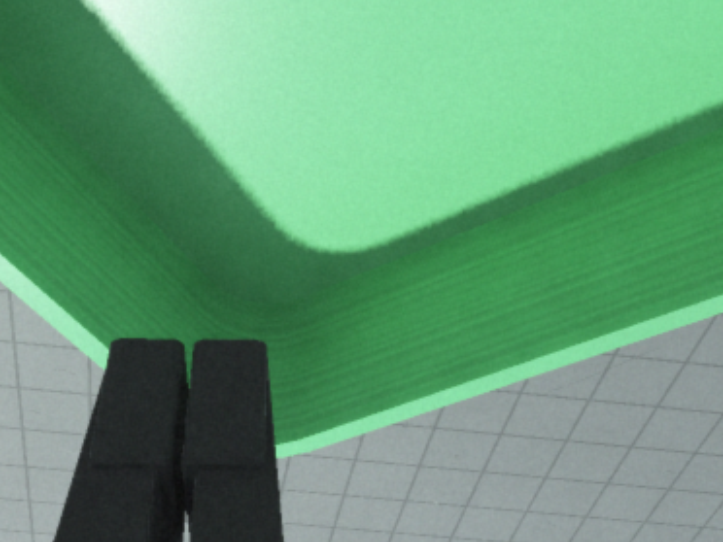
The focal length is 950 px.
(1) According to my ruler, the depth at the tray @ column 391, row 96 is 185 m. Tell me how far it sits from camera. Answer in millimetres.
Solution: It looks closer to 185 millimeters, so I'd double-check that 185 m.
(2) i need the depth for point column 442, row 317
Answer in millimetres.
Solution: ~200 millimeters
